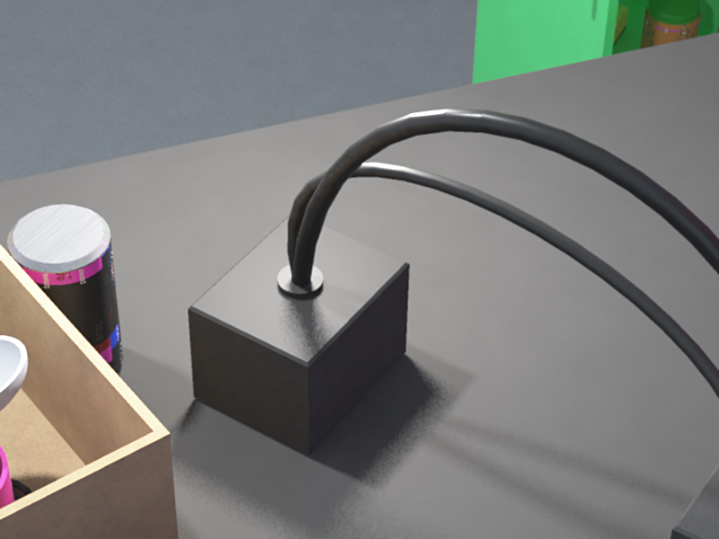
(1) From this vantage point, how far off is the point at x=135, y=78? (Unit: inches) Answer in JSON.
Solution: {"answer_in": 120.6}
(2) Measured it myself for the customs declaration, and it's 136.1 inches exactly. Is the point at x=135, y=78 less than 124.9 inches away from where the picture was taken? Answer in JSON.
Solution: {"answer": false}
